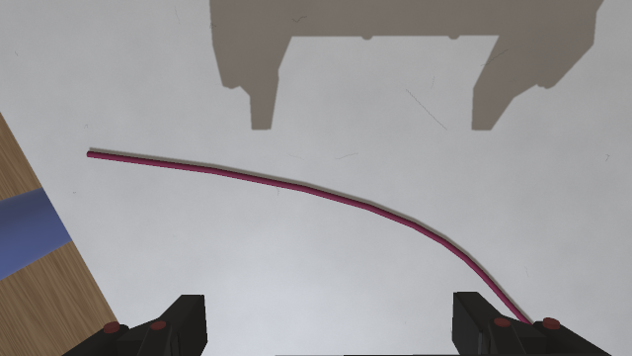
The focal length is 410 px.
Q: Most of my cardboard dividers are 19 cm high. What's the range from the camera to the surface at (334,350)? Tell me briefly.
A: The surface at (334,350) is at a depth of 26.6 cm.
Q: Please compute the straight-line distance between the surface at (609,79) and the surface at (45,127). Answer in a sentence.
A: In the real scene, the surface at (609,79) and the surface at (45,127) are separated by 32.4 cm, point to point.
